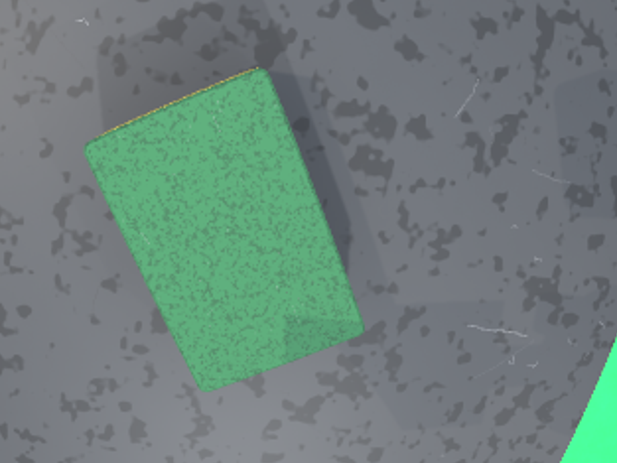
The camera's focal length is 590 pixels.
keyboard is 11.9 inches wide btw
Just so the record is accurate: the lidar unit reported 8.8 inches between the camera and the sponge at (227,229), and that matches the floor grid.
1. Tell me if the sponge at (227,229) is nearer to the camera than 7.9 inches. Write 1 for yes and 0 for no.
0
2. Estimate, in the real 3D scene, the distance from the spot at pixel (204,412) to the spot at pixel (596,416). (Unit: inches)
57.1 inches
